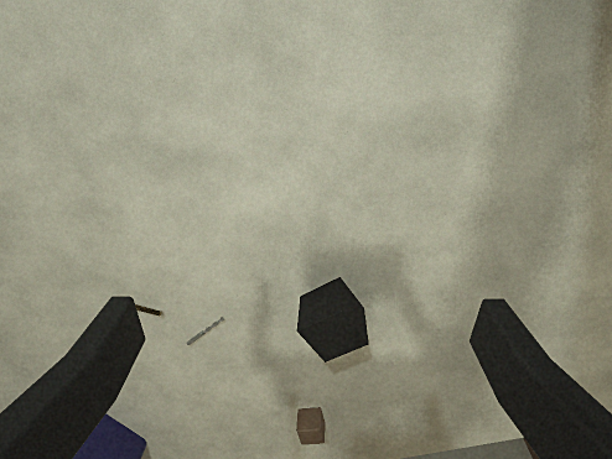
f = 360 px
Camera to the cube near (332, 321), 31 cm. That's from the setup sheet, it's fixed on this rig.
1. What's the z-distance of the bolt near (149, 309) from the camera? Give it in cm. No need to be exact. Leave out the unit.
37
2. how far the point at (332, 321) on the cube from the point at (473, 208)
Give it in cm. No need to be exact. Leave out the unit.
15
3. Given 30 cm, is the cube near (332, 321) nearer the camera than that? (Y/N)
N
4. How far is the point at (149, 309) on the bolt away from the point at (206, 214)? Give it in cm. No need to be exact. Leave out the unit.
13
